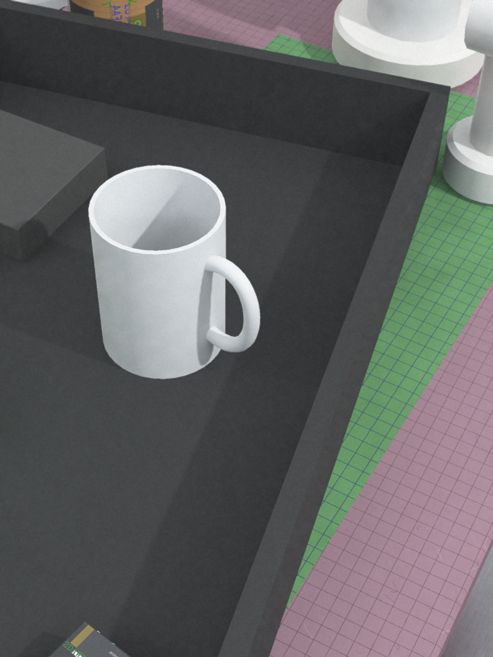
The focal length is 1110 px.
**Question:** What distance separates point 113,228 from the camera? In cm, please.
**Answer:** Around 71.1 cm.

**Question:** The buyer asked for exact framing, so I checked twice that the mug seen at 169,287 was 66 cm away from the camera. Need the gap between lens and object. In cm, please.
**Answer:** 66 cm.

